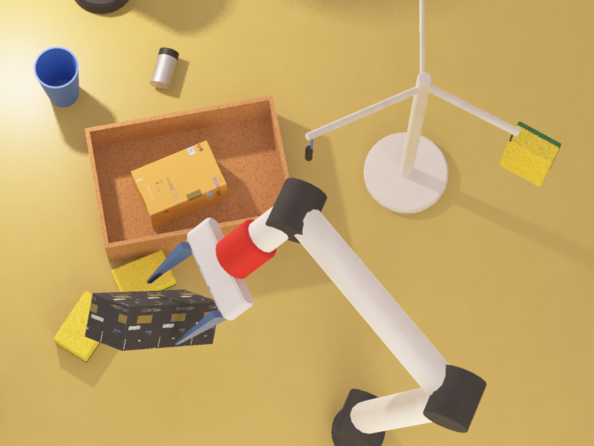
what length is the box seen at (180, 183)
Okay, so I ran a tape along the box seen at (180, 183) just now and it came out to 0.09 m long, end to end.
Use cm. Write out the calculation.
Real span: about 9.0 cm (as stated)
So the length is 9.0 cm.
